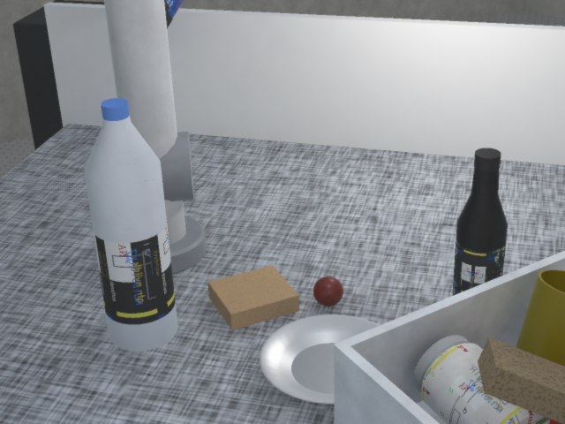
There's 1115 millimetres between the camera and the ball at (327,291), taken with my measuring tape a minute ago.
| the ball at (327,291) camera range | 1115 millimetres. |
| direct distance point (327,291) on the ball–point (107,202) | 299 millimetres. |
